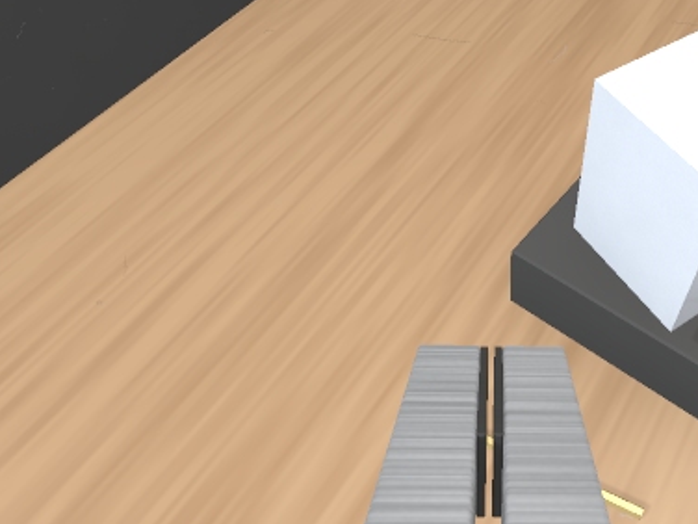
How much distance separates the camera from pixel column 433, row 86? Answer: Seen from the camera, pixel column 433, row 86 lies at a depth of 28.9cm.
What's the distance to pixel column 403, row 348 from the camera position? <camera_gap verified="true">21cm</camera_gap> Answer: Pixel column 403, row 348 is at a depth of 21cm.
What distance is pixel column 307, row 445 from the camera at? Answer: Pixel column 307, row 445 sits 19.9cm from the camera.
